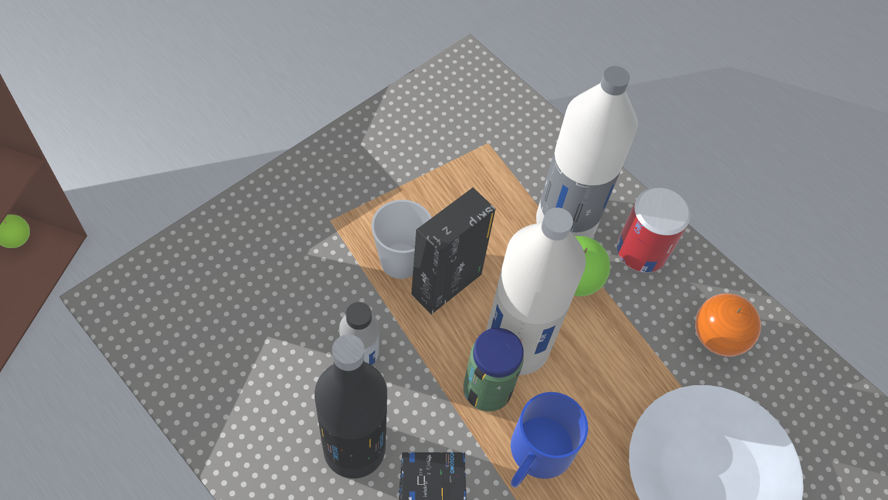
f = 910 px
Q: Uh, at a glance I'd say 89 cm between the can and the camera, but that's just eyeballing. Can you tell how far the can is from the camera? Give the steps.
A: True size ≈ 12.3 cm
Opposite edges: (633, 269), (672, 190)
Size in the image = √((672 - 633)² + (269 - 190)²) = 88 px
Depth = focal length · true size / size in the image = 910 · 12.3 / 88 = 127.2 cm
